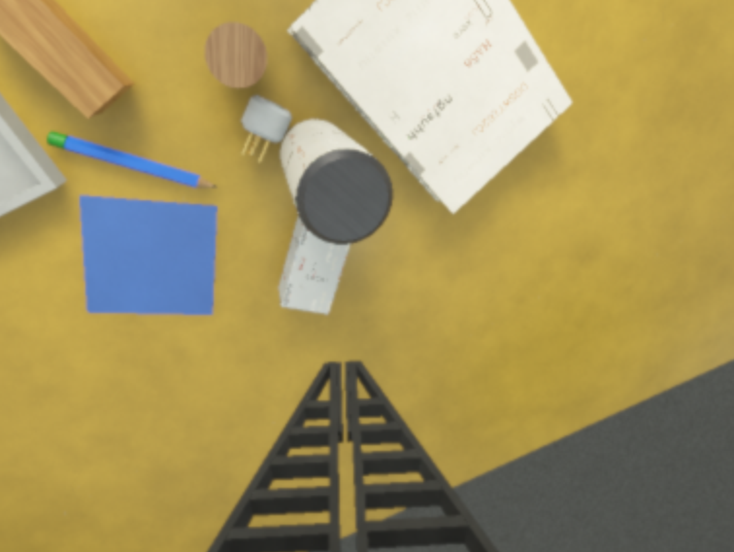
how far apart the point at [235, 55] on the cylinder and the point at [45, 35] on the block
0.116 meters
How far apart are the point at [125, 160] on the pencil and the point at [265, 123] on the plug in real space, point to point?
0.104 meters
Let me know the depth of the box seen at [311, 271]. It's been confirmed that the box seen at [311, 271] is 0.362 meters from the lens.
0.362 meters
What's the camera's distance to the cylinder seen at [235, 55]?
0.256 meters
